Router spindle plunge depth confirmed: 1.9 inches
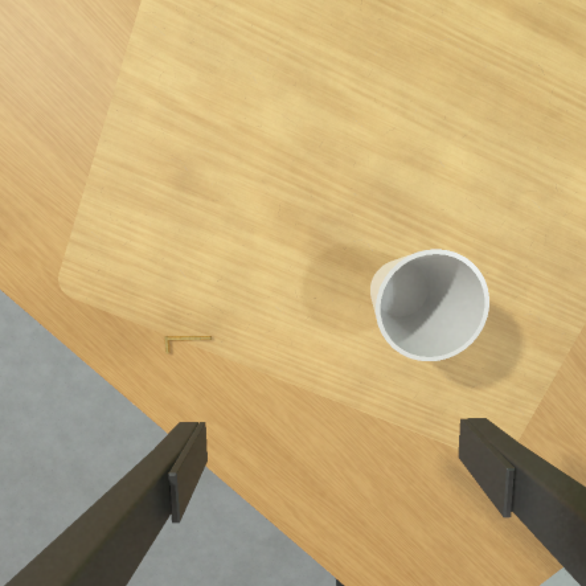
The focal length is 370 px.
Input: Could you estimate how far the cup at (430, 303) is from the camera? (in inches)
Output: The distance from the camera to the cup at (430, 303) is 11.9 inches.
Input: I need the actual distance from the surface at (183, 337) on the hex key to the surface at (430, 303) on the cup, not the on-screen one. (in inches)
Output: The vector from the surface at (183, 337) on the hex key to the surface at (430, 303) on the cup has a length of 8.4 inches.
